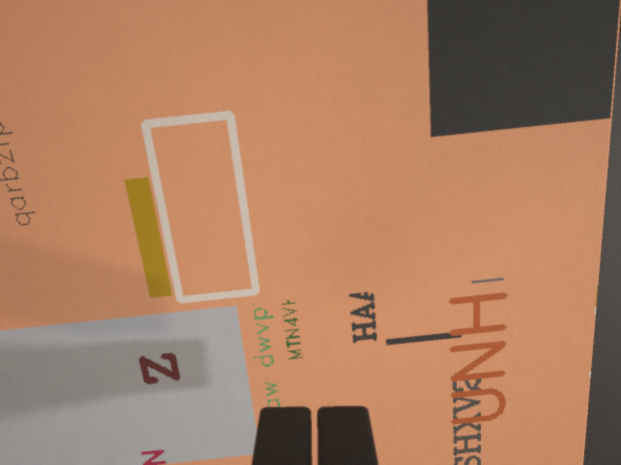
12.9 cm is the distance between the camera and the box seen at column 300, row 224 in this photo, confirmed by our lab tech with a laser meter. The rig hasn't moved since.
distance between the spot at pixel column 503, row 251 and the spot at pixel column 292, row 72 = 7.9 cm
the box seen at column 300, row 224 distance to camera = 12.9 cm
